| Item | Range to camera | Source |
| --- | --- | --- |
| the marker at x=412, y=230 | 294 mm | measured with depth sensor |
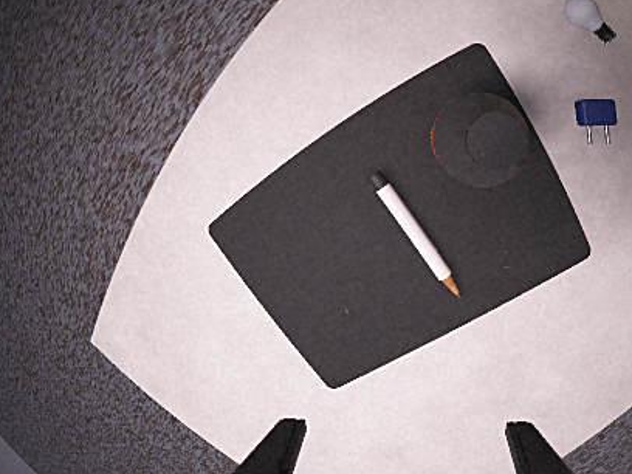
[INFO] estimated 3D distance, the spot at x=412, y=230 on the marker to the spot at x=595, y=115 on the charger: 172 mm
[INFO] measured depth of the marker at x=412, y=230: 294 mm
